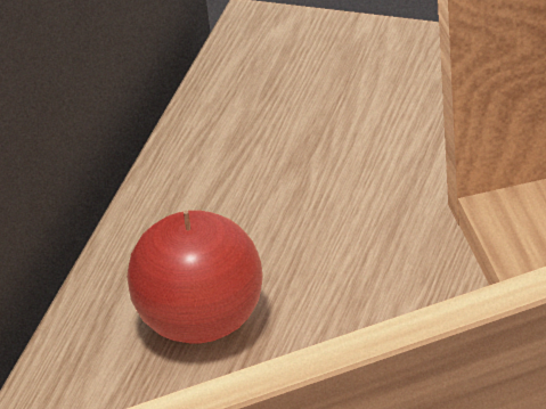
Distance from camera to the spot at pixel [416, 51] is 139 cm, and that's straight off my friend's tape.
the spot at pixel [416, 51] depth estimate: 139 cm
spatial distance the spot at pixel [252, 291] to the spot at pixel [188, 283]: 4 cm
